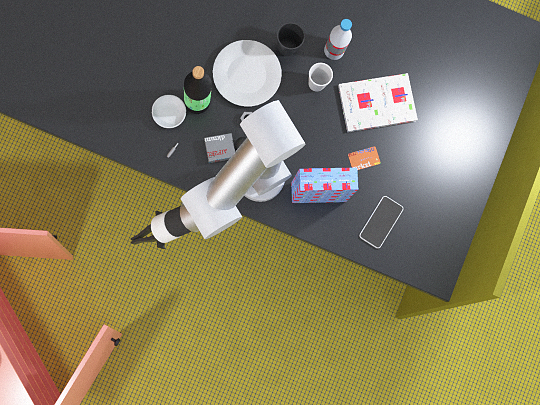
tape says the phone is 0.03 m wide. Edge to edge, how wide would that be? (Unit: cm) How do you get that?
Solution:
True span ≈ 3.0 cm (given)
So the width is 3.0 cm.
